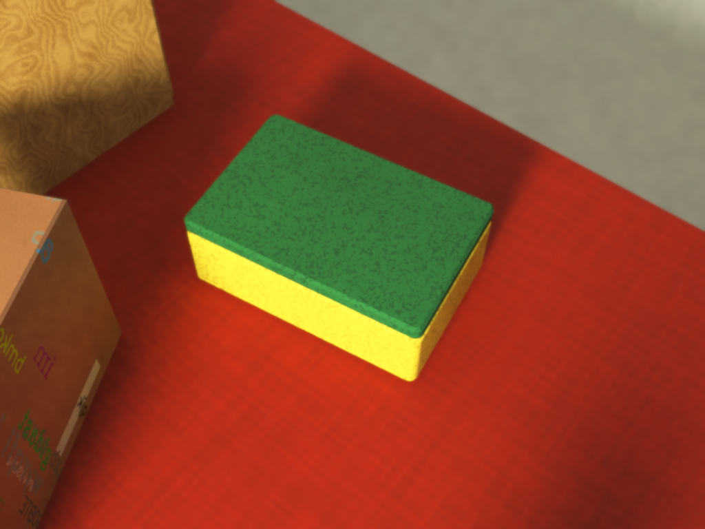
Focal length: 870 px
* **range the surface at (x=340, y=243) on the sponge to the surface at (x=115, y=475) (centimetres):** 10
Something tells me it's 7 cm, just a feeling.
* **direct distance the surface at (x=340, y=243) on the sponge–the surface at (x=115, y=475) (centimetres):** 10
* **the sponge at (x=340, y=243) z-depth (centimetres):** 28
